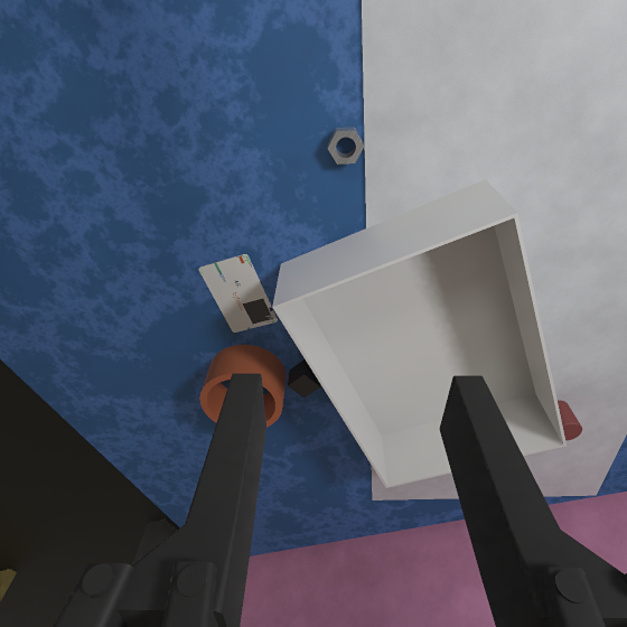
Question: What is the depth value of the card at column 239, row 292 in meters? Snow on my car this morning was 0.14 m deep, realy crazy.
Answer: 0.442 m

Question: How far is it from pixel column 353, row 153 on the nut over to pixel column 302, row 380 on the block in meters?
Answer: 0.245 m

